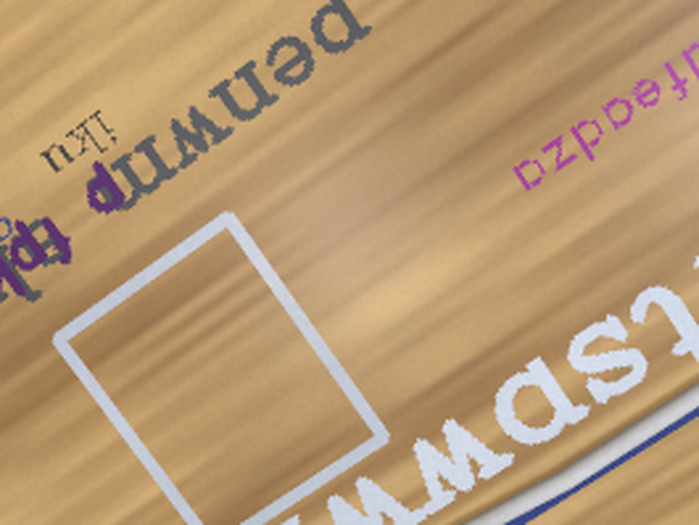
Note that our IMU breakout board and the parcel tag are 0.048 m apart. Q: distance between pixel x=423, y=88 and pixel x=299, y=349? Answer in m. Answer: 0.045 m
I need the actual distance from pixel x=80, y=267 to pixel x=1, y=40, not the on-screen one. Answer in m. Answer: 0.037 m
